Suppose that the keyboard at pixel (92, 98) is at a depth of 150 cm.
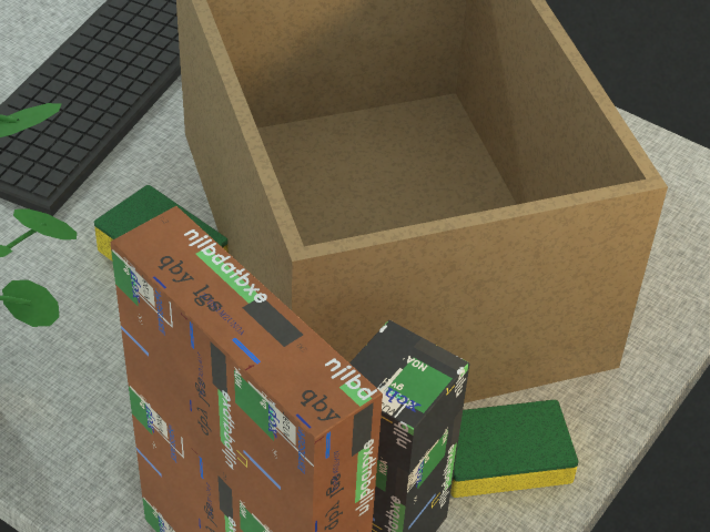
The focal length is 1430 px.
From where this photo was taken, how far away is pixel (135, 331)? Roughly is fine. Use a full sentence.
Relative to the camera, pixel (135, 331) sits at a depth of 97 cm.

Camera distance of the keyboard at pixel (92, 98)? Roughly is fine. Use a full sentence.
The range from the camera to the keyboard at pixel (92, 98) is 150 cm.

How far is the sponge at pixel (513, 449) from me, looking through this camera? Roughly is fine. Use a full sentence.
The distance from the camera to the sponge at pixel (513, 449) is 119 cm.

